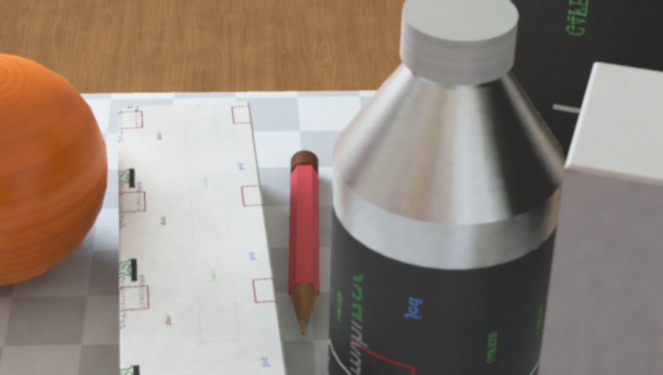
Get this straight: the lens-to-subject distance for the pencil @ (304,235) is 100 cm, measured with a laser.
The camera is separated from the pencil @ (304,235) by 100 cm.
